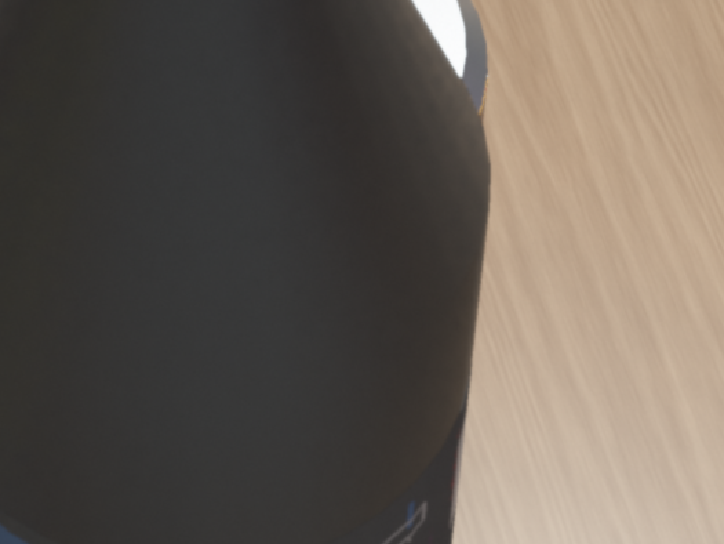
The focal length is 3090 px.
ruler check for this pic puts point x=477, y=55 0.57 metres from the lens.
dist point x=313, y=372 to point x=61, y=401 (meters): 0.03
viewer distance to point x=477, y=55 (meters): 0.57
